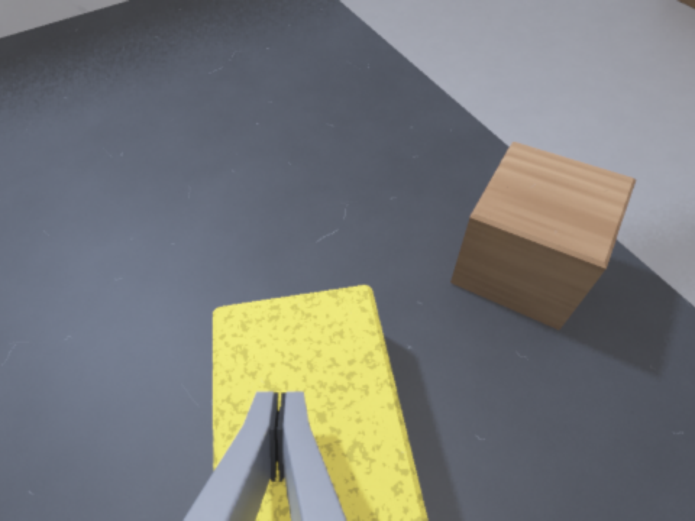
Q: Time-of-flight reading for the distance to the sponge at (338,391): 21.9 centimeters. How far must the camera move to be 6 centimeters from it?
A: 15.9 centimeters
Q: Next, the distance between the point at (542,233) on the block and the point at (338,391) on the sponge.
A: 12.9 centimeters
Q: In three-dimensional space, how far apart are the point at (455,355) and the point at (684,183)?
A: 213.5 centimeters
